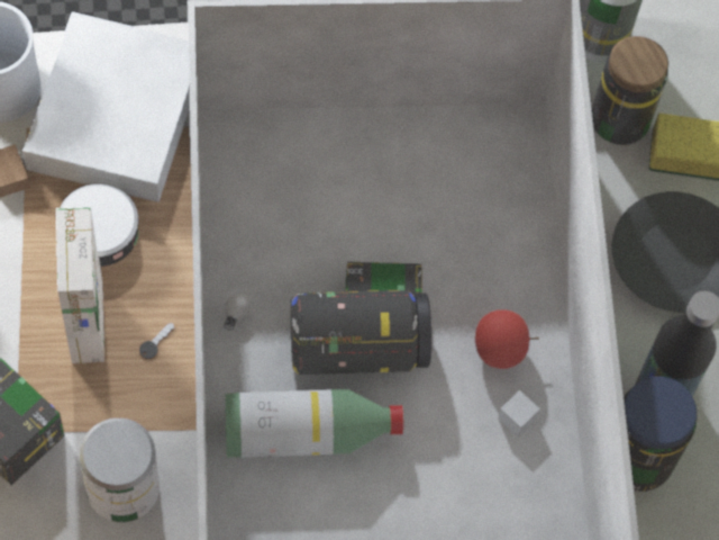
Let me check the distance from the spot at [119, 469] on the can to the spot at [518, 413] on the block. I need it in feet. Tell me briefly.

About 1.4 feet, straight-line.

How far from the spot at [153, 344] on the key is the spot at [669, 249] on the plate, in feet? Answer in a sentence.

They're about 1.9 feet apart.

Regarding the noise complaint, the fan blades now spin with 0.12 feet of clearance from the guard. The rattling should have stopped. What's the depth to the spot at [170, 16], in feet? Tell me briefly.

Close to 11.4 feet.

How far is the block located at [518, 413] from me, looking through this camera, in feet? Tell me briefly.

Estimated at 7.1 feet.

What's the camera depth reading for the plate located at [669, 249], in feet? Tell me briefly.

7.5 feet.

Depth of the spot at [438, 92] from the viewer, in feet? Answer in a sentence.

The spot at [438, 92] sits about 7.6 feet away.

